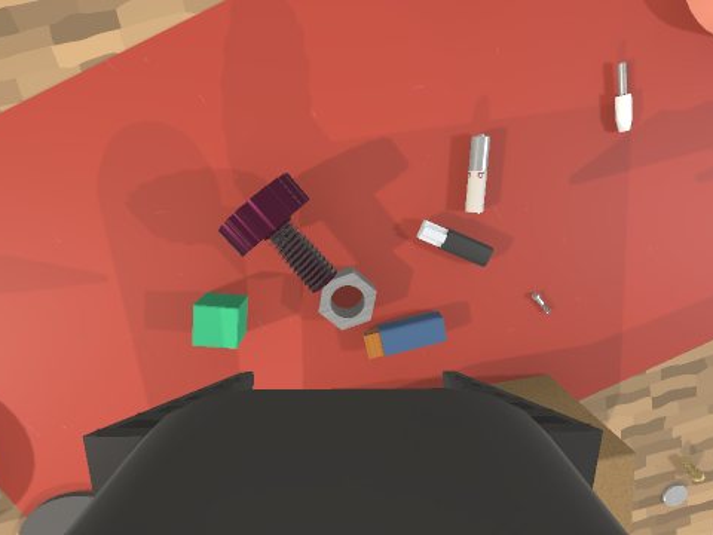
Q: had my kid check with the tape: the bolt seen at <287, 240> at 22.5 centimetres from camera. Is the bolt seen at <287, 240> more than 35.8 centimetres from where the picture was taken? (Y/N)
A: N
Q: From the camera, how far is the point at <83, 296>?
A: 26.1 centimetres
